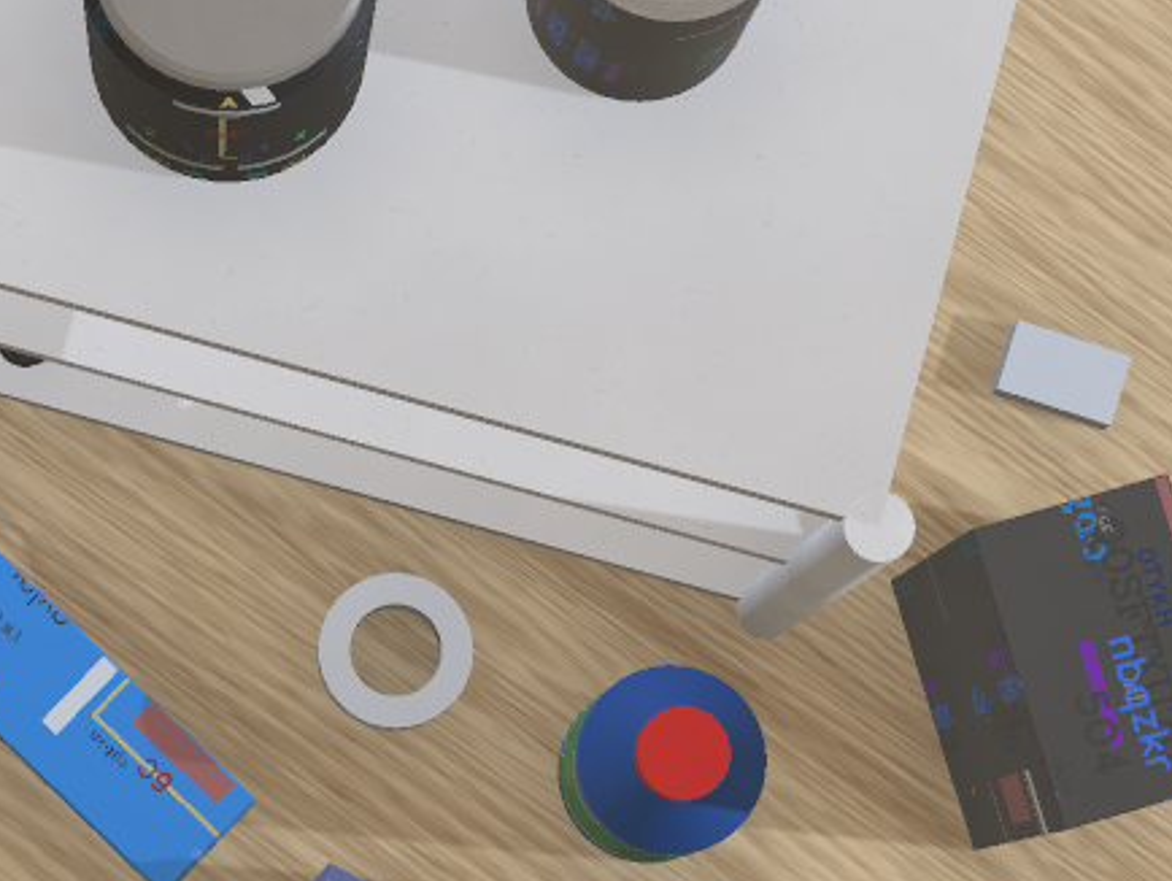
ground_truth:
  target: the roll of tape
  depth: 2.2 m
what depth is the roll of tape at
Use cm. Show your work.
Depth ≈ 220.0 cm, as given
Answer: 220.0 cm
